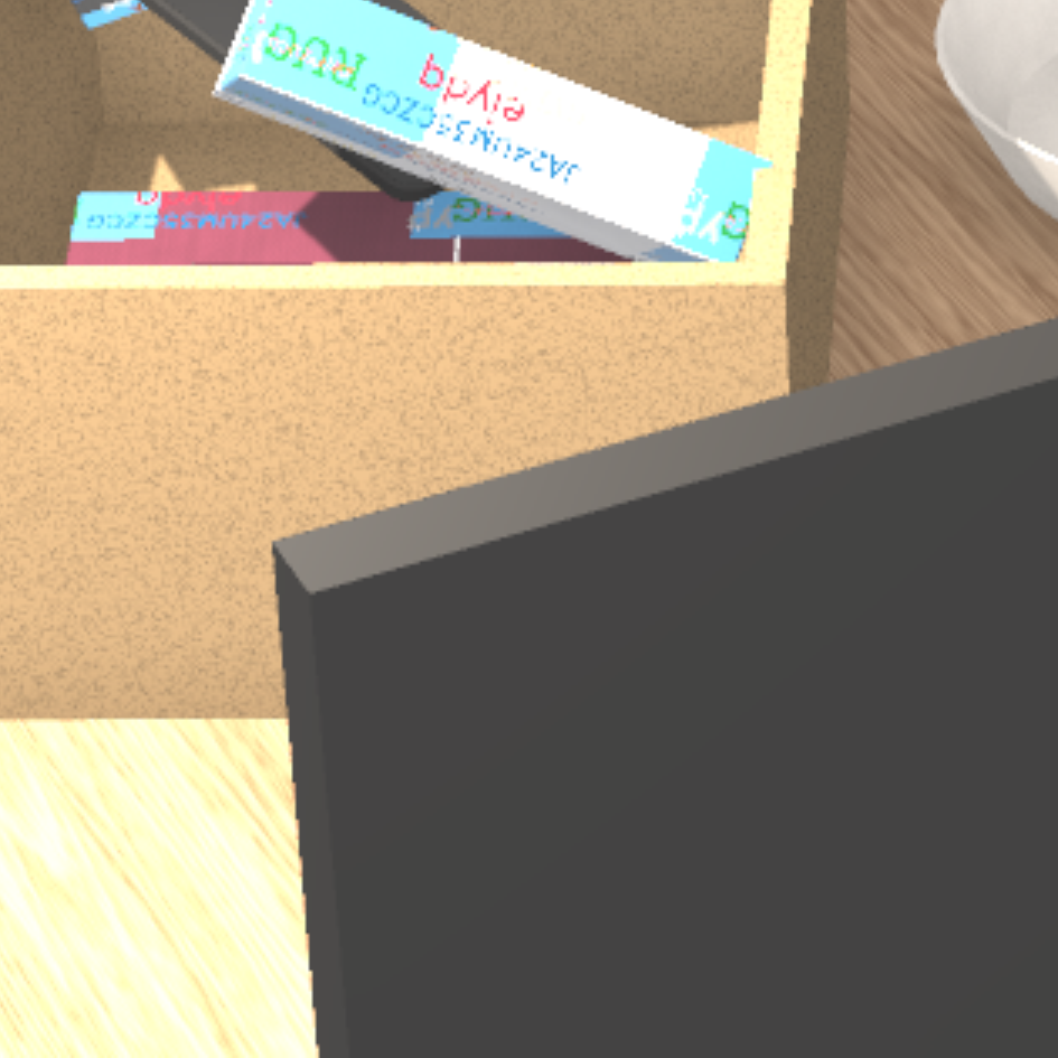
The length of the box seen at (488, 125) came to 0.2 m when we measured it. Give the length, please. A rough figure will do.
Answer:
0.2 m
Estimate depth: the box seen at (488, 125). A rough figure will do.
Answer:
2.3 m
